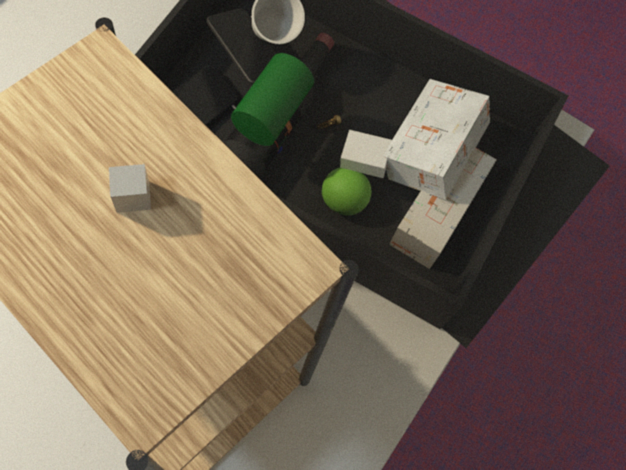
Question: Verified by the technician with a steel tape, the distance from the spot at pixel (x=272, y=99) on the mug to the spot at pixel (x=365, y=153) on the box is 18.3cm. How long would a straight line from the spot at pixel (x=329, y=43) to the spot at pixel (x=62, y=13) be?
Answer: approx. 51.1cm

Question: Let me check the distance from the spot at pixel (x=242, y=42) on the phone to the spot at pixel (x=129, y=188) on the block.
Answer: approx. 69.7cm

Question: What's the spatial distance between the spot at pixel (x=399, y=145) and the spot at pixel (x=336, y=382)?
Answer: approx. 39.9cm

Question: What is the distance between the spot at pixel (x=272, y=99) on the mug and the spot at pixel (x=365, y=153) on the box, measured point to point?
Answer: 18.3cm

